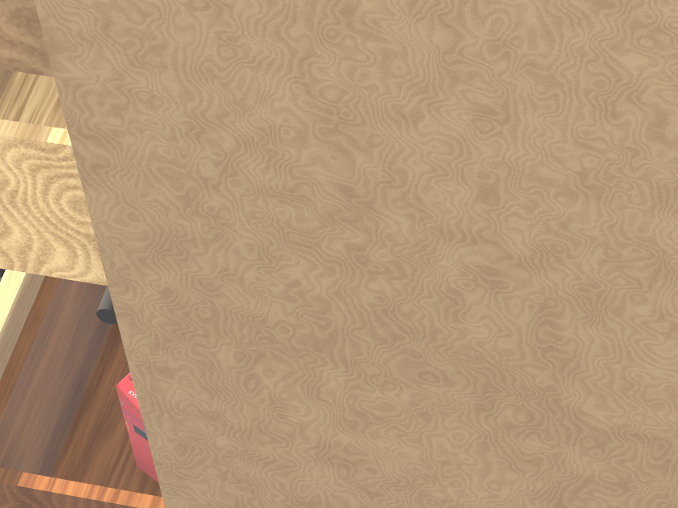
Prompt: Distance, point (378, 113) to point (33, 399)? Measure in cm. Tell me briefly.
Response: 45 cm or so.

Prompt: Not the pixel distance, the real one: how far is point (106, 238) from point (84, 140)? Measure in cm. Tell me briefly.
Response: About 5.9 cm.

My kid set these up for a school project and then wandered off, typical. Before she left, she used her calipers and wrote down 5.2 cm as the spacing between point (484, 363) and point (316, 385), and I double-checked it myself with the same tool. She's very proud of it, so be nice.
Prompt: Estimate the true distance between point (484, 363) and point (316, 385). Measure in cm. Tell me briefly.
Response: 5.2 cm, going by the figure you gave.

